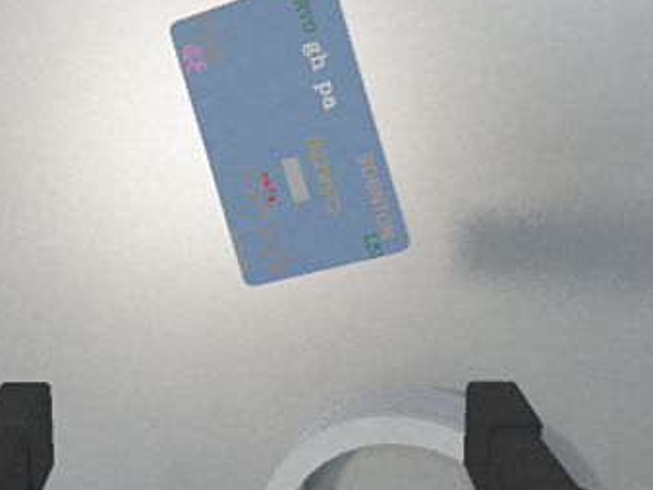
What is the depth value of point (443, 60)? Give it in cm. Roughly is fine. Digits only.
27
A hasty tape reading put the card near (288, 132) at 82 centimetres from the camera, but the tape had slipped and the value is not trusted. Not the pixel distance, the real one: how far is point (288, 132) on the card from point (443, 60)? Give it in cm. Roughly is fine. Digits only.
5
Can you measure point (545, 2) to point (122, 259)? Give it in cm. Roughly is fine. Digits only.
15
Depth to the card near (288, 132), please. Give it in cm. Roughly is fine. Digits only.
28
